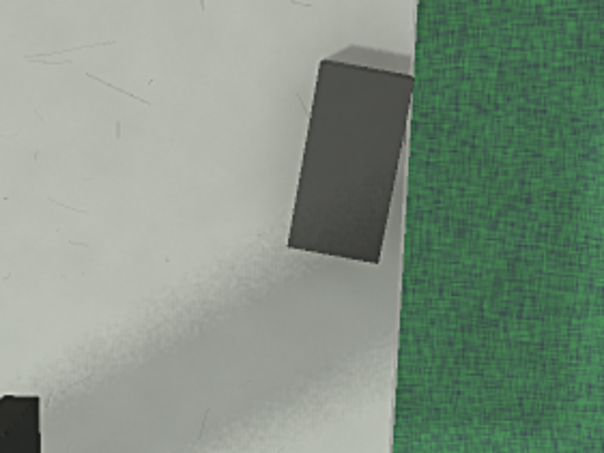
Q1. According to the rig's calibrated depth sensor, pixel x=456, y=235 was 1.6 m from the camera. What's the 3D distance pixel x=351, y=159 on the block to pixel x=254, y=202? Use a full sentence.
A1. From pixel x=351, y=159 on the block to pixel x=254, y=202 it is 0.09 m.

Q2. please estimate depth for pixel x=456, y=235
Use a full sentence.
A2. Along the camera's viewing axis, pixel x=456, y=235 is 1.6 m out.

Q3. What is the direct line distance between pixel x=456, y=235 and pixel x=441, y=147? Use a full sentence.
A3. In the real scene, pixel x=456, y=235 and pixel x=441, y=147 are separated by 0.17 m, point to point.

